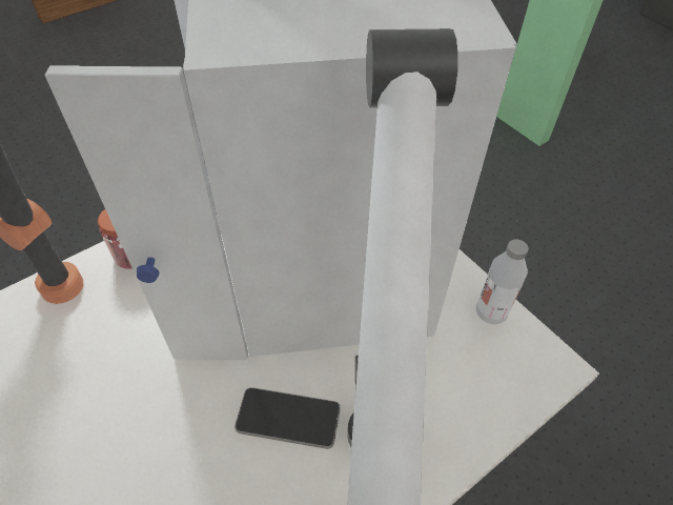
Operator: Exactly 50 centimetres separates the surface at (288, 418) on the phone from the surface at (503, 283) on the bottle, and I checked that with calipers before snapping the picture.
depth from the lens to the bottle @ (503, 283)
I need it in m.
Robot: about 1.134 m
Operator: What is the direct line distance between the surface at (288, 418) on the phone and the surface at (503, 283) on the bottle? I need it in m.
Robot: 0.5 m
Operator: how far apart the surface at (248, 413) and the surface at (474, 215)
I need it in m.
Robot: about 1.84 m
